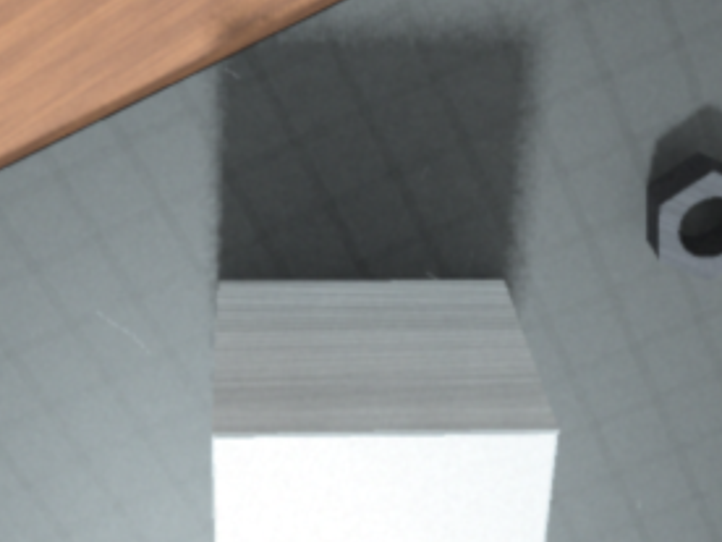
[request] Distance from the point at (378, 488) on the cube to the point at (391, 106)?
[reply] That's roughly 60 millimeters.
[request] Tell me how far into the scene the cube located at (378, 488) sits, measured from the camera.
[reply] Its depth is about 181 millimeters.
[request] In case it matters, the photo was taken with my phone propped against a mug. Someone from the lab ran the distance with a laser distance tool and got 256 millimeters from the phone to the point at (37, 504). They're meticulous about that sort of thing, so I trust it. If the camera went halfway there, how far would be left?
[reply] That comes to 128 millimeters.
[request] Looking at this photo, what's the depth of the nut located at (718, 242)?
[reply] The depth is 236 millimeters.
